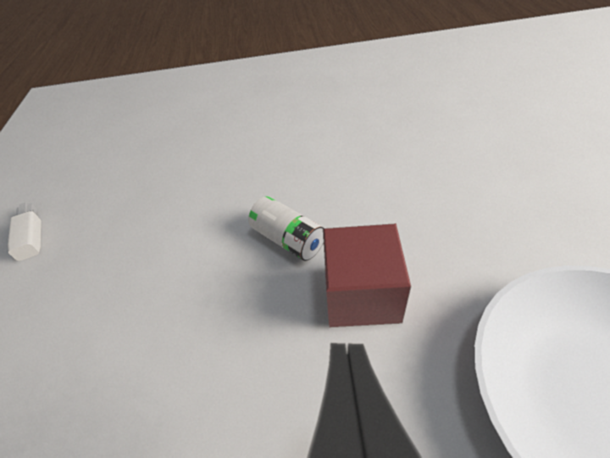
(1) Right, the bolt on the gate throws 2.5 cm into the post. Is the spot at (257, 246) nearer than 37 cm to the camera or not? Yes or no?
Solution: yes
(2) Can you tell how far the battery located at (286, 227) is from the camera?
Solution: approx. 25 cm
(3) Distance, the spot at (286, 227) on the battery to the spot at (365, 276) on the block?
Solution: approx. 7 cm
